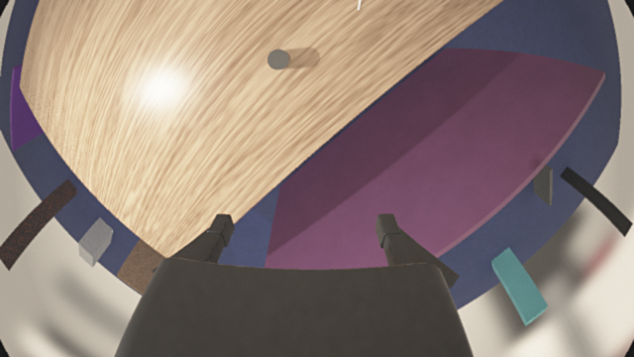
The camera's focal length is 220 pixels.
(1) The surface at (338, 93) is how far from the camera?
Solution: 364 mm.
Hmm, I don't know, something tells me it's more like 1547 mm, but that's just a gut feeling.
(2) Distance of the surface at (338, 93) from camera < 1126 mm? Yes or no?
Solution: Yes.
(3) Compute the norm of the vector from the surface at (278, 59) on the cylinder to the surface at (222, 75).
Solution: 115 mm.
